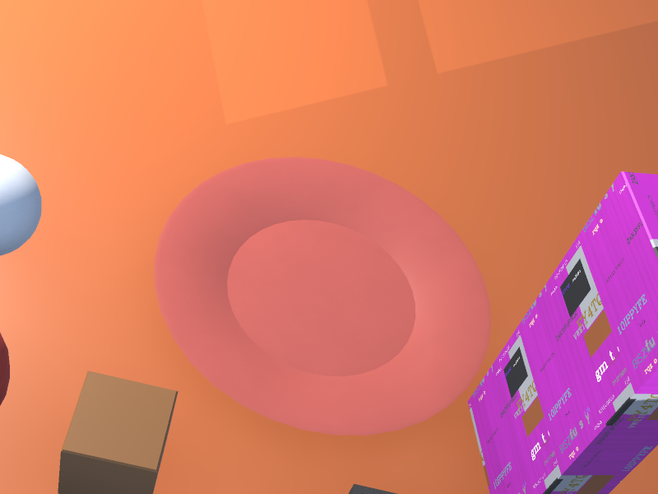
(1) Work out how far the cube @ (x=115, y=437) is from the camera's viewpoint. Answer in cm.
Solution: 44.9 centimetres
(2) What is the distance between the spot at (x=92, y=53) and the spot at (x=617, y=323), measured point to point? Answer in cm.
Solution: 41.9 centimetres
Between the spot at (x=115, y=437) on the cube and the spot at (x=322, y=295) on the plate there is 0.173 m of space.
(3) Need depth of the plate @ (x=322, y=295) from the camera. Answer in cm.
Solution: 58.2 centimetres
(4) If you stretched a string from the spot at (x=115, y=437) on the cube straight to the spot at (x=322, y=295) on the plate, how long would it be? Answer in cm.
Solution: 17.3 centimetres
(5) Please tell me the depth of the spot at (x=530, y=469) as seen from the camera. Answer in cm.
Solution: 48.4 centimetres
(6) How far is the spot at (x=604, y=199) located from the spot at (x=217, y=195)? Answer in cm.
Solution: 25.4 centimetres
